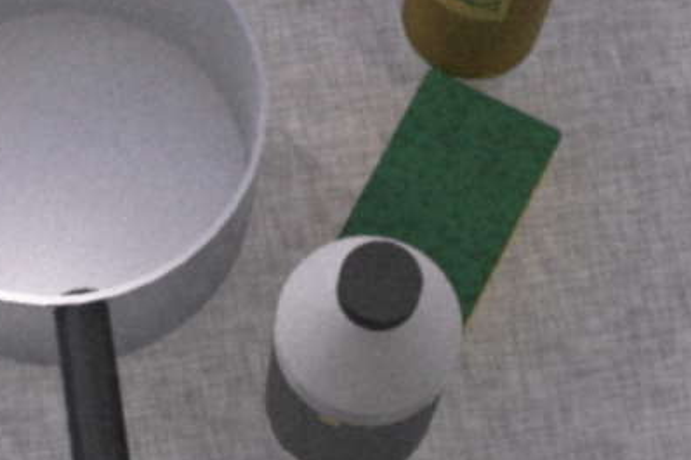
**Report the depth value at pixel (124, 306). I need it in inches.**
About 37.9in.

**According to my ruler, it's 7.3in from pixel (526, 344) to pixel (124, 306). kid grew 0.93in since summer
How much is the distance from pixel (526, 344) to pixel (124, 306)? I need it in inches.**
7.3in.

